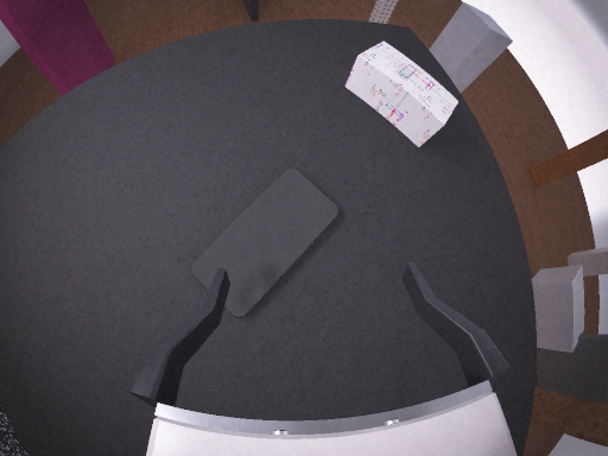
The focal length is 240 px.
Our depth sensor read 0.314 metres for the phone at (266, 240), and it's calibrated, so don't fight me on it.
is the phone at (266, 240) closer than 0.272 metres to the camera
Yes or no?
No
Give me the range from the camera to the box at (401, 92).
0.323 metres
